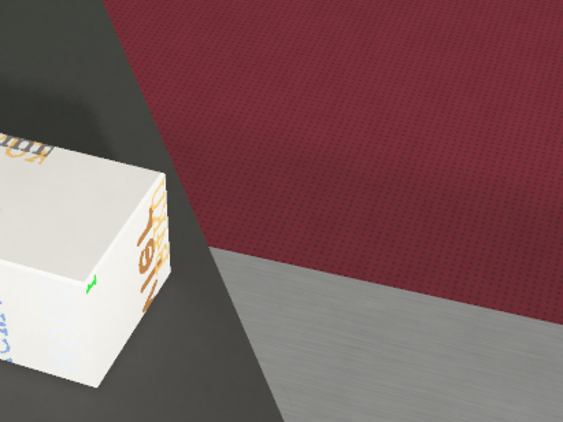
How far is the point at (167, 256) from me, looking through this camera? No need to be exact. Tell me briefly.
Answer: The distance from the camera to the point at (167, 256) is 37 cm.
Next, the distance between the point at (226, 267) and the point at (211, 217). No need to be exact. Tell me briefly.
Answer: Measured in 3D, the distance from the point at (226, 267) to the point at (211, 217) is 128 cm.
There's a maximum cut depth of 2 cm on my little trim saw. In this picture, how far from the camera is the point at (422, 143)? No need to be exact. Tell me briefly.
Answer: In camera coordinates, the point at (422, 143) has a depth of 239 cm.
